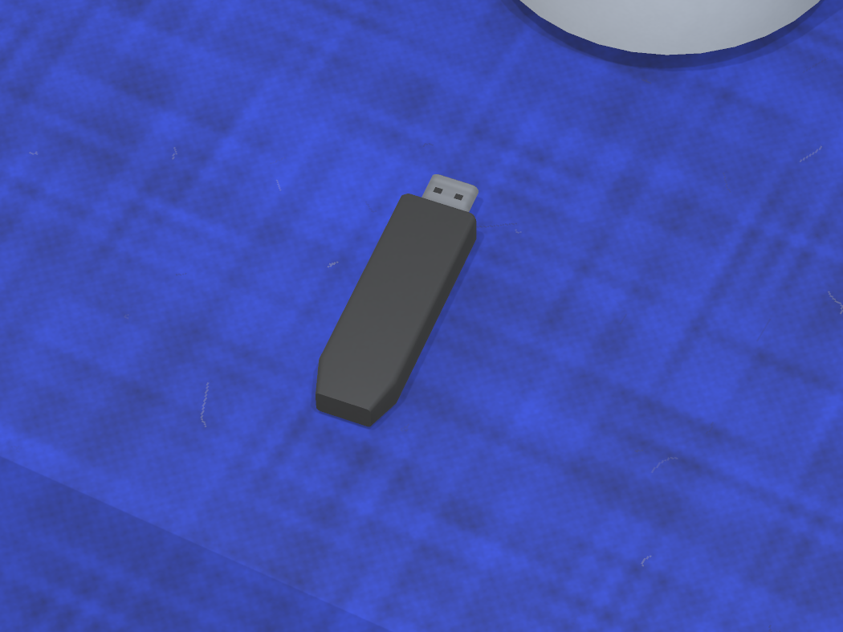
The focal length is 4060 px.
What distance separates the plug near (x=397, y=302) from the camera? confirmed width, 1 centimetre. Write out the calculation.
Real size = 1.0 cm, as given
Edge pixels: (359, 280), (437, 318)
Size in the image = √((437 - 359)² + (318 - 280)²) = 87 px
Distance from the camera = focal length × real size / size in the image = 4060 × 1.0 / 87 = 46.7 cm
